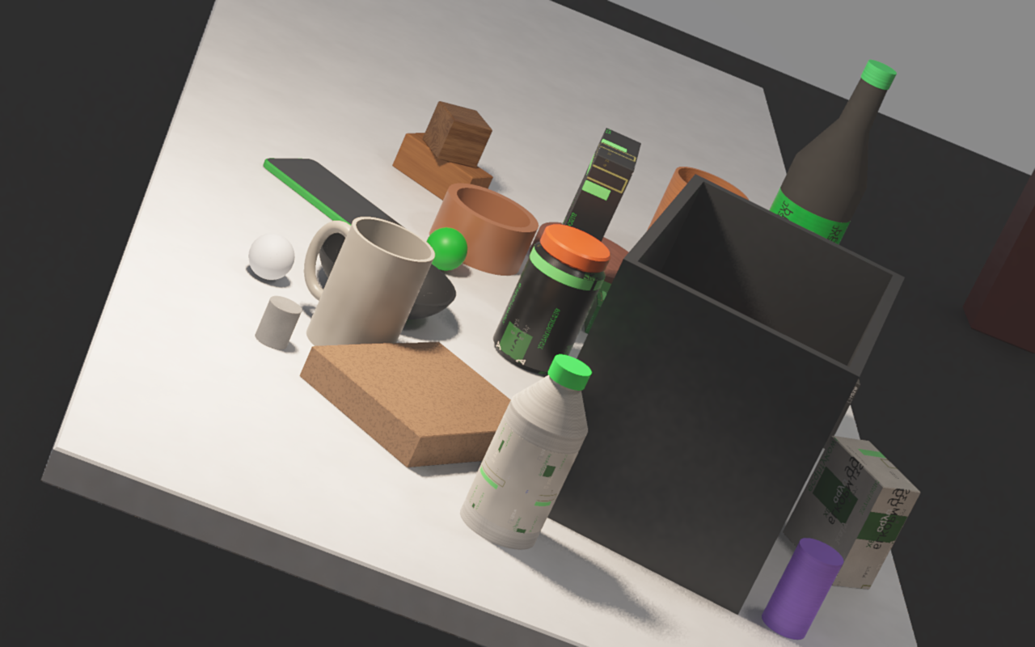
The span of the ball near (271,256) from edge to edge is 4 cm.
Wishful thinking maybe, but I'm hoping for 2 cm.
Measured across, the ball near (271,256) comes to 4 cm.
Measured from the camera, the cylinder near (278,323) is 229 cm away.
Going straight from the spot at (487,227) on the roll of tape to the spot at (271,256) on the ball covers 30 cm.
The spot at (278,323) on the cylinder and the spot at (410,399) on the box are 13 cm apart.
